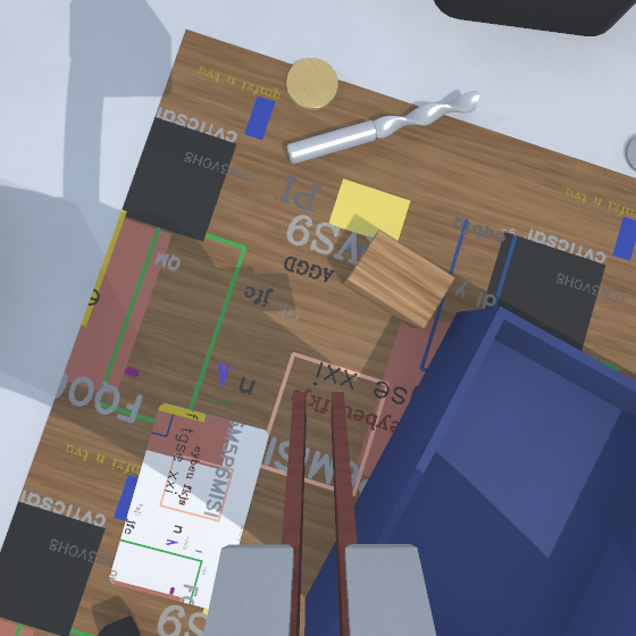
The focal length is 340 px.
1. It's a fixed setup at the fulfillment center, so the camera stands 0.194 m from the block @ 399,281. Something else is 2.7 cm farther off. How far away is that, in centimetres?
22.1 cm
